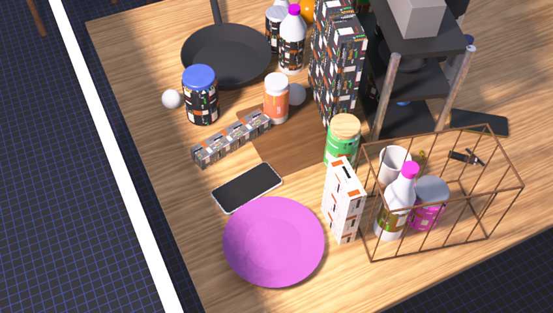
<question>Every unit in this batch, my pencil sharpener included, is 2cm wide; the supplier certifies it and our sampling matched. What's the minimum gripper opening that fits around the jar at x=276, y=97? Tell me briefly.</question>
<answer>6cm or so.</answer>
